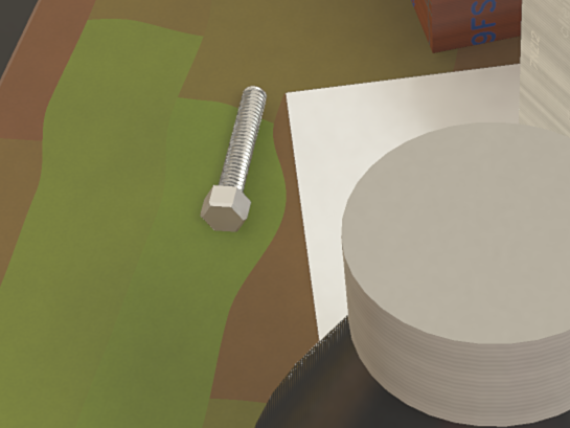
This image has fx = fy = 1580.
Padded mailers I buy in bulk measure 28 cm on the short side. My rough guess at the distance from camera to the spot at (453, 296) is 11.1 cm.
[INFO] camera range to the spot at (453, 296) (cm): 15.1
